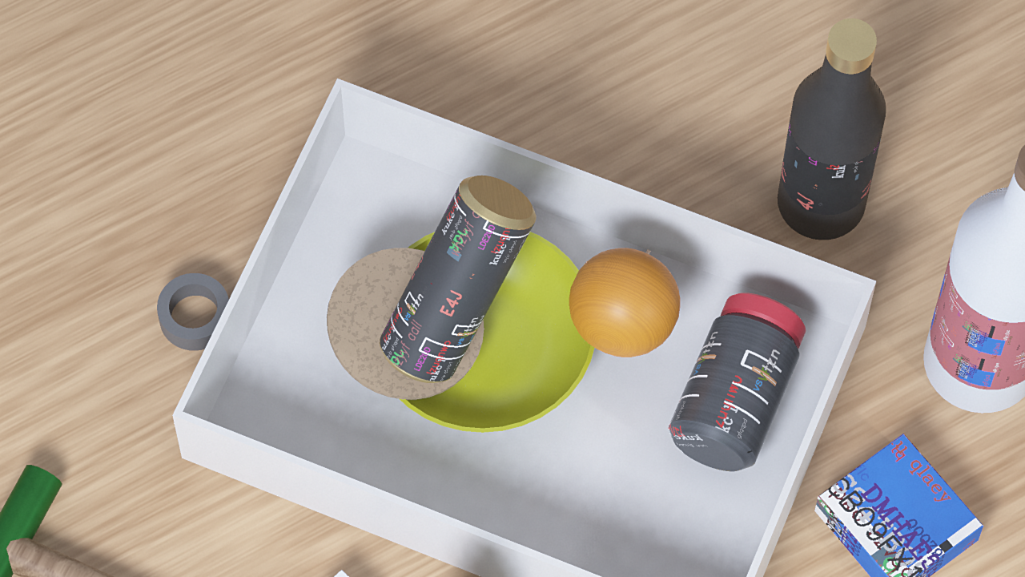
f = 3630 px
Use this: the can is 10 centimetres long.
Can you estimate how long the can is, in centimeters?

10 centimetres

